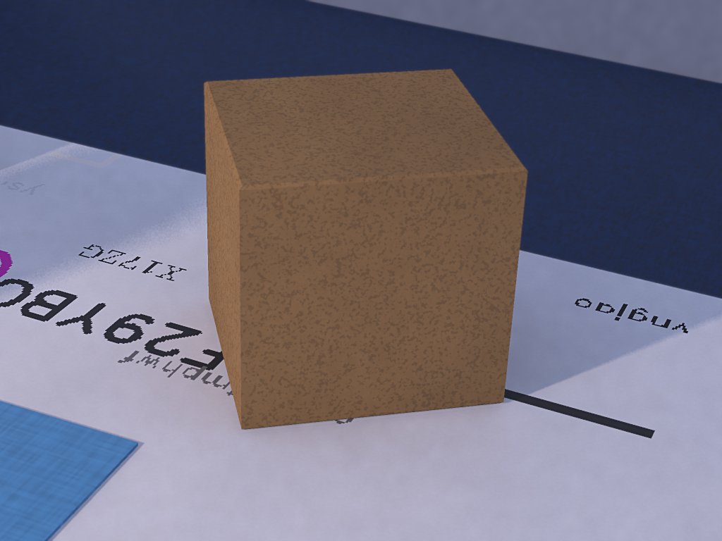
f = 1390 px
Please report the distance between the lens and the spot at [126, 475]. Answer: Around 334 mm.
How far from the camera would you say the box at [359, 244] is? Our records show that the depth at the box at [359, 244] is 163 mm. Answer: 163 mm from the camera.
